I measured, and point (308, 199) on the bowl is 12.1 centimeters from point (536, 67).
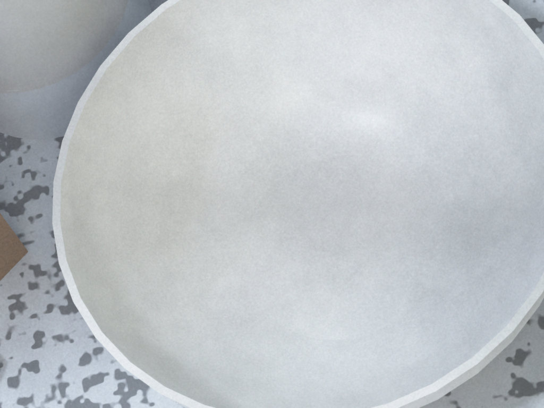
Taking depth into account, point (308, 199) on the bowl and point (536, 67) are 12.1 centimeters apart.
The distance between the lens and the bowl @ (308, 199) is 93.7 centimeters.
